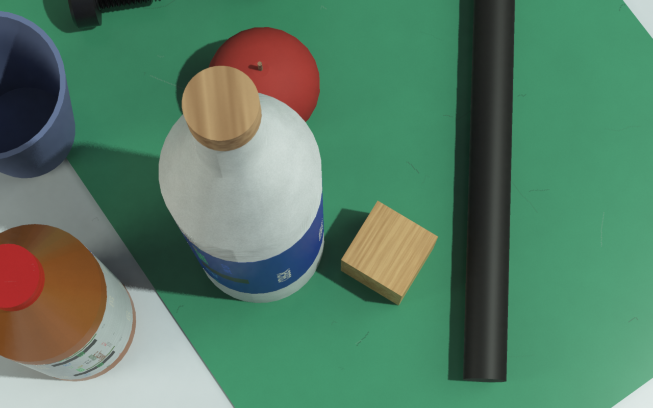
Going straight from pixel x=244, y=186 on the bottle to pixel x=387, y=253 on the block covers 203 mm.
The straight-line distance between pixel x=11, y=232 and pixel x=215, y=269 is 105 mm.
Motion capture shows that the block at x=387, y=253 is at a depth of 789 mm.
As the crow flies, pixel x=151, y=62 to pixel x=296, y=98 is 109 mm.
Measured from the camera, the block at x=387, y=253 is 789 mm away.
